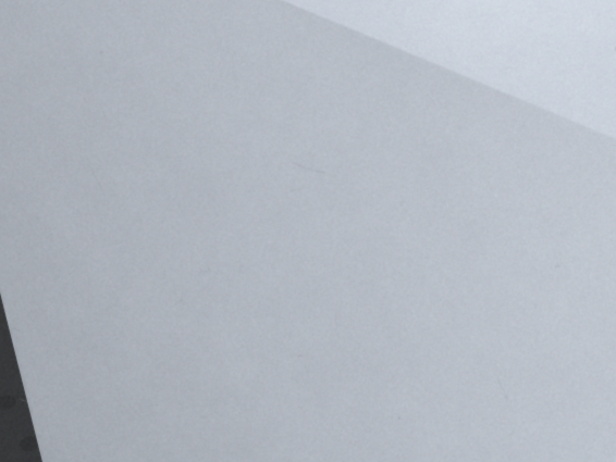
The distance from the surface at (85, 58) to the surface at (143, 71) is 3.1 centimetres.
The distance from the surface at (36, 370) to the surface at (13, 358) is 34 centimetres.
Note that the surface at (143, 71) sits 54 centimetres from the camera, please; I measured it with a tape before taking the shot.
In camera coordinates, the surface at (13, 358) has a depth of 107.2 centimetres.
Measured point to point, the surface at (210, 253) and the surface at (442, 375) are 10.9 centimetres apart.
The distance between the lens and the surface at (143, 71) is 54 centimetres.
